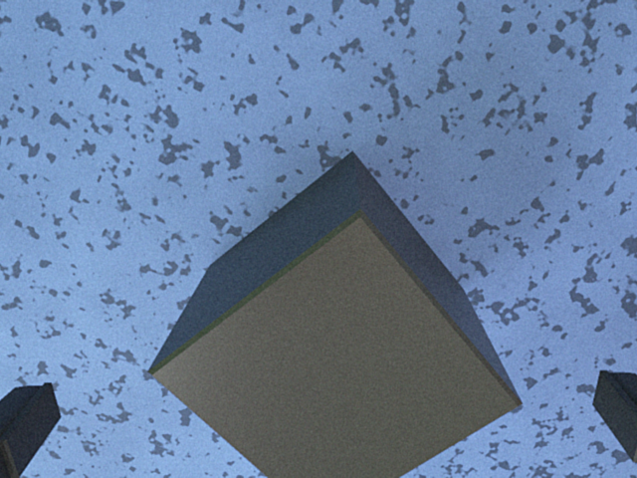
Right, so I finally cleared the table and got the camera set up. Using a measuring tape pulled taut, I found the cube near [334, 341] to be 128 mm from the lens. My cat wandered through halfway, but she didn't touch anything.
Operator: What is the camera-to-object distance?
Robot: 128 mm, as you mentioned.
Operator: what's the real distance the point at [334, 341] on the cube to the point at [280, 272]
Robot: Straight line: 23 mm.
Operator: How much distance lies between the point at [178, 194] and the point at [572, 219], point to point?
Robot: Straight line: 151 mm.
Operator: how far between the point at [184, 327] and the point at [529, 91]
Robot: Straight line: 139 mm.
